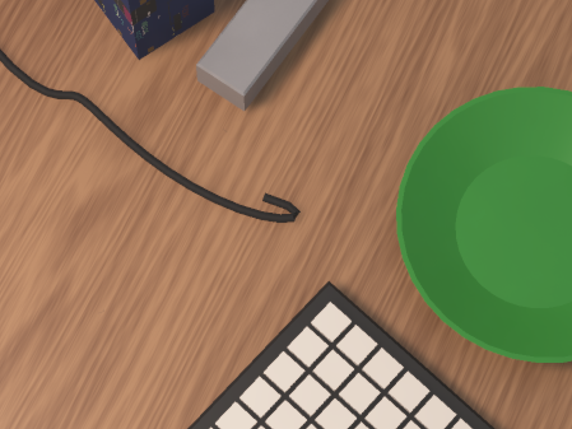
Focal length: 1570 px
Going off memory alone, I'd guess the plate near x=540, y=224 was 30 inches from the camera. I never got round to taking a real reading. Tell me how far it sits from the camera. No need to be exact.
35 inches.

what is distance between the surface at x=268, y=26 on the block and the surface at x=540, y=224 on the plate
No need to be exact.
8 inches.

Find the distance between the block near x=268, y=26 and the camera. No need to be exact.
36 inches.

